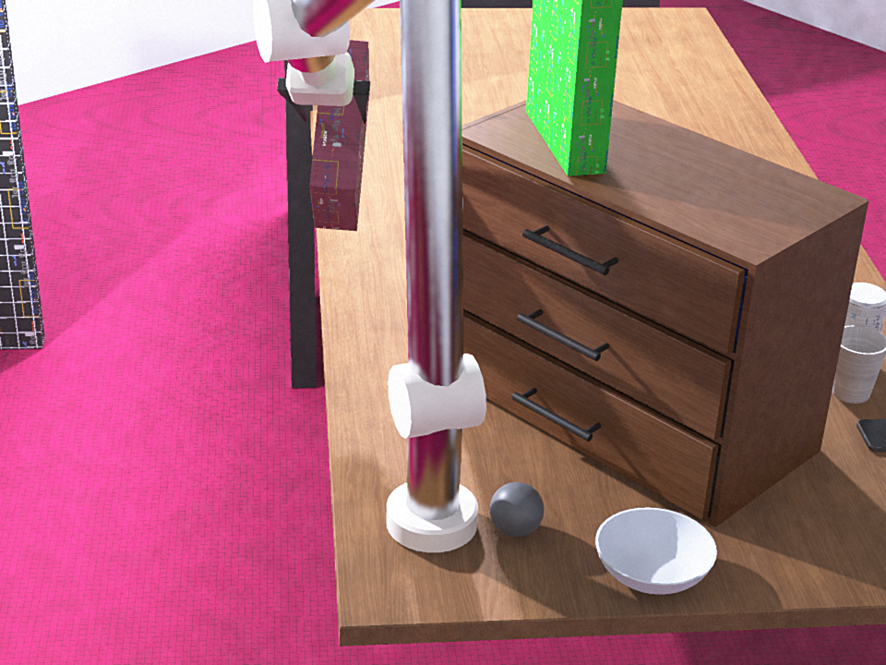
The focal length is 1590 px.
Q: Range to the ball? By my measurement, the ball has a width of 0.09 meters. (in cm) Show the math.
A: True span ≈ 9.0 cm, as given
Endpoints: (490, 509), (544, 509)
Span in pixels = 544 - 490 = 54 px
Depth = focal length · true span / span in pixels = 1590 · 9.0 / 54 = 265.0 cm
